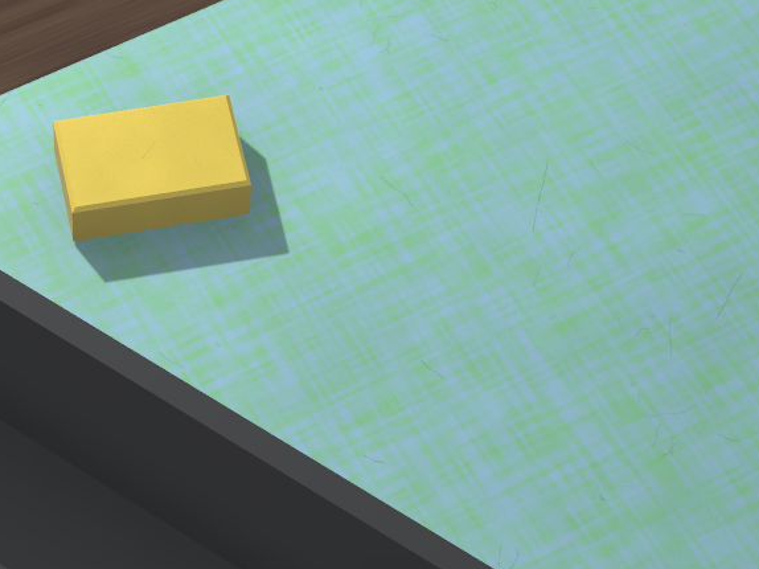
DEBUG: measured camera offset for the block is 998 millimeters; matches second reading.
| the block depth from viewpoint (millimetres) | 998 |
